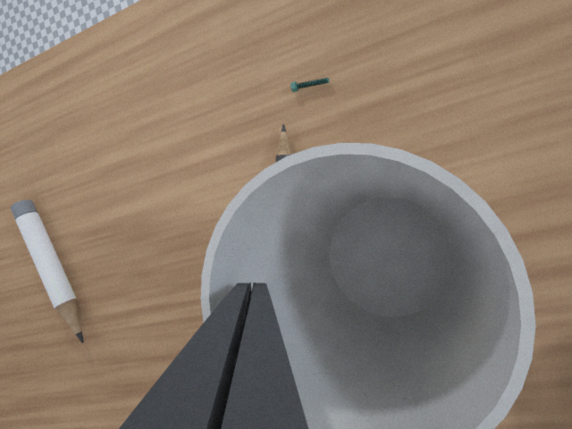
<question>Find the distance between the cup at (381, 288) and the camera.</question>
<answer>Along the camera's viewing axis, the cup at (381, 288) is 20.4 centimetres out.</answer>
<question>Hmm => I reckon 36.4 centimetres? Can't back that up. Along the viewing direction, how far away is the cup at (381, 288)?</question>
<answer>Along the camera's viewing axis, the cup at (381, 288) is 20.4 centimetres out.</answer>
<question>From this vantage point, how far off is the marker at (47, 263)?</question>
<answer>The range from the camera to the marker at (47, 263) is 27.3 centimetres.</answer>
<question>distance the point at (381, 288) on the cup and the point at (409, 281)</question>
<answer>The straight-line distance between the point at (381, 288) on the cup and the point at (409, 281) is 1.4 centimetres.</answer>
